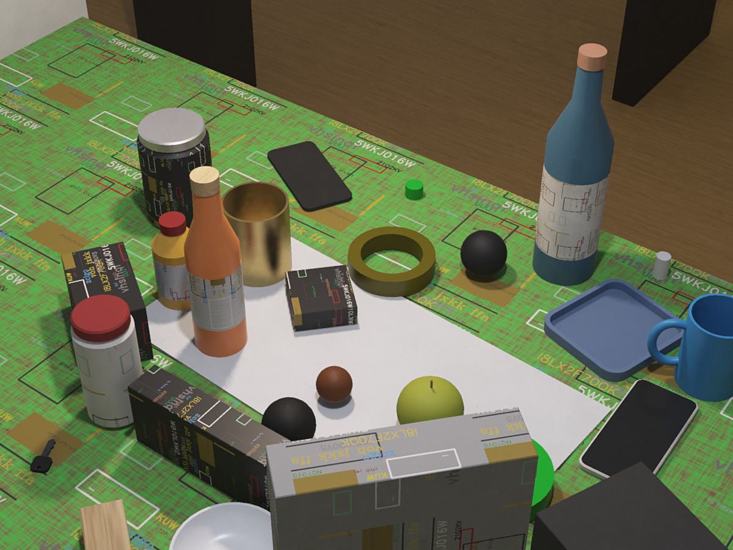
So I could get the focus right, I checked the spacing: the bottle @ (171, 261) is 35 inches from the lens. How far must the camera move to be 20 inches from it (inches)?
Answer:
15 inches
